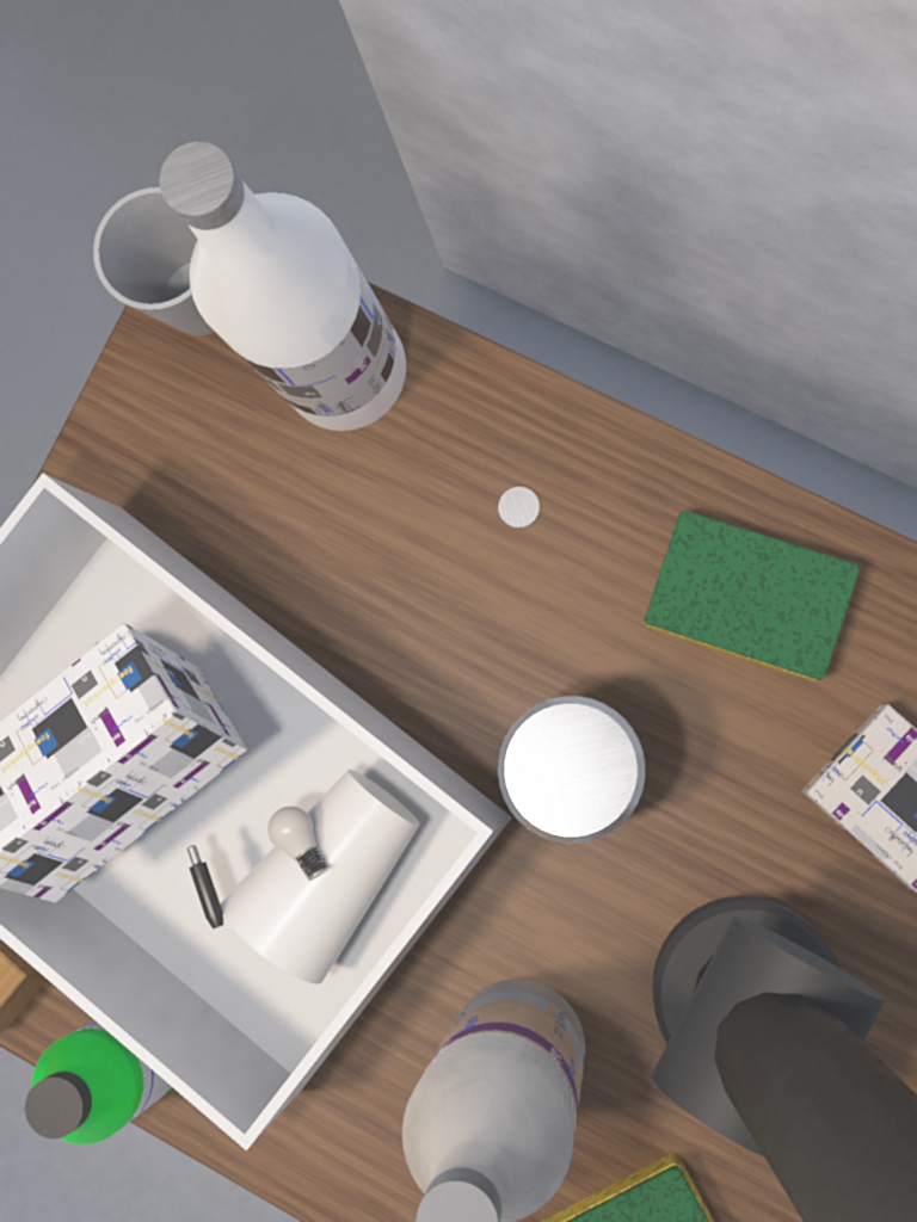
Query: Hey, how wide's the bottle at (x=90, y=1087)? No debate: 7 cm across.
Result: From what you told me, 7 cm.
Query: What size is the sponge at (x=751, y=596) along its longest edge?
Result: 11.5 cm end to end.
